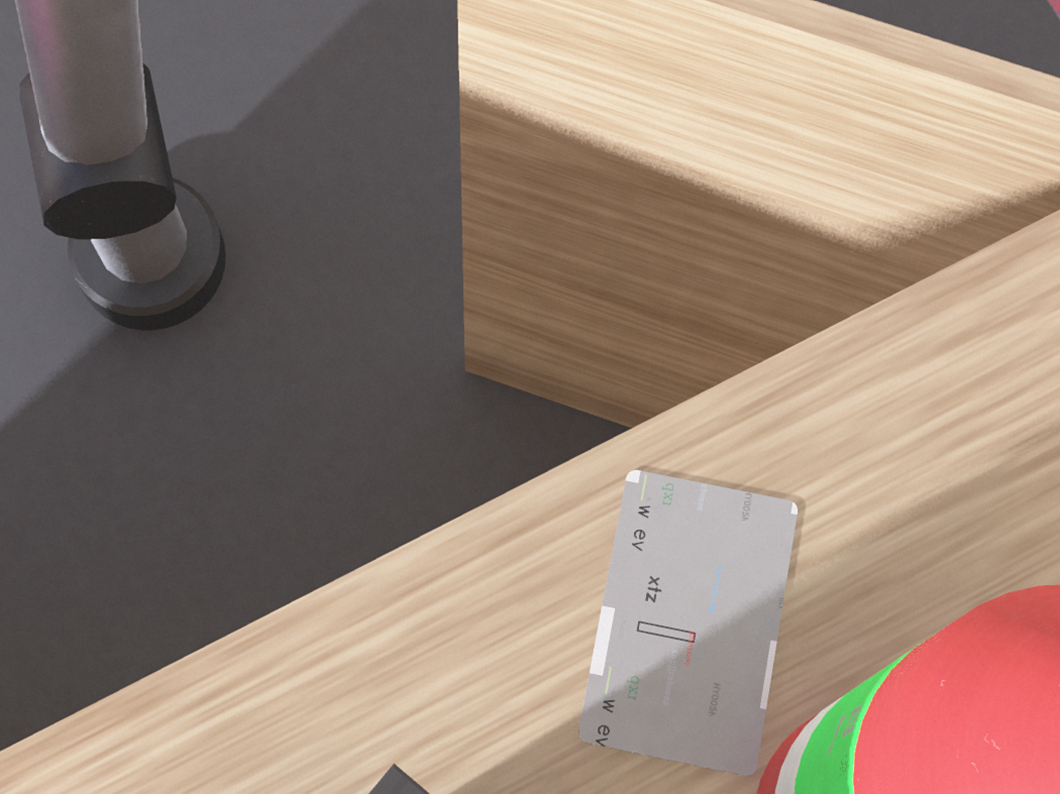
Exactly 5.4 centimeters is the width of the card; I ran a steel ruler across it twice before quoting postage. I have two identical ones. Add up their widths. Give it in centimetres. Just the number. 10.8
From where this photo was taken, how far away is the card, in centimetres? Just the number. 55.7
